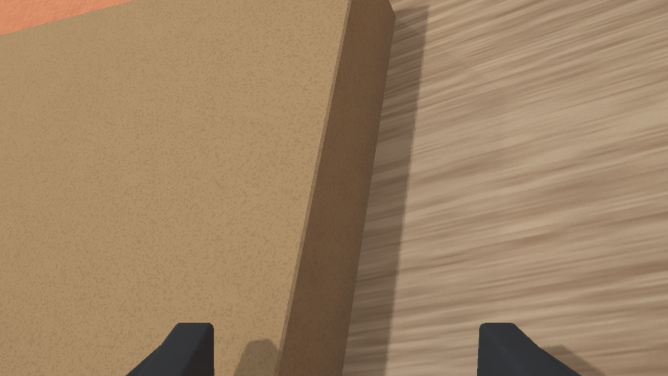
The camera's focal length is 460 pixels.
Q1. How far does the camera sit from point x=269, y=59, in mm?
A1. ~167 mm

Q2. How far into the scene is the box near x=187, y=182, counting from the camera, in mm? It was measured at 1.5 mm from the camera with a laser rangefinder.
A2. I think there's been a mix-up: it looks like 159 mm, not 1.5 mm.

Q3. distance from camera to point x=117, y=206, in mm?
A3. ~169 mm

